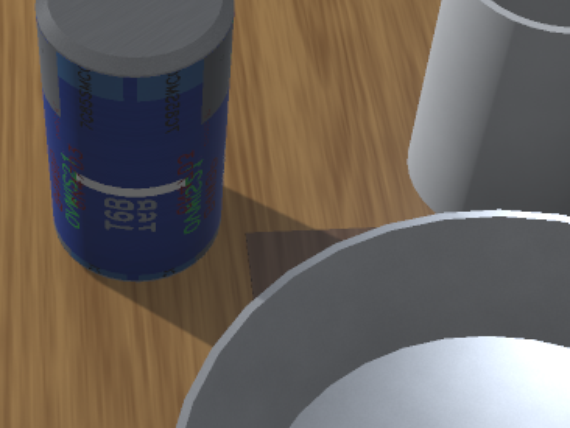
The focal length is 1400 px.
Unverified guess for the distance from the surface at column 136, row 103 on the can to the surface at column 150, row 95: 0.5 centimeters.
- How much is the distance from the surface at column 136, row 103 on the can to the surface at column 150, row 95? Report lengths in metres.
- 0.006 metres
